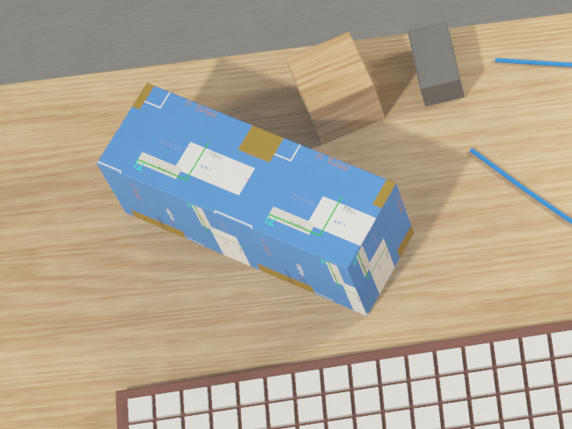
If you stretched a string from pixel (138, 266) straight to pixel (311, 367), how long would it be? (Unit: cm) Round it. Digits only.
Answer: 16
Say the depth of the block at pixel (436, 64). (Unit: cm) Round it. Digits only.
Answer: 162
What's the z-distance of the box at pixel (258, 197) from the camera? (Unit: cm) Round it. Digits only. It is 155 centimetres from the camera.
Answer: 155
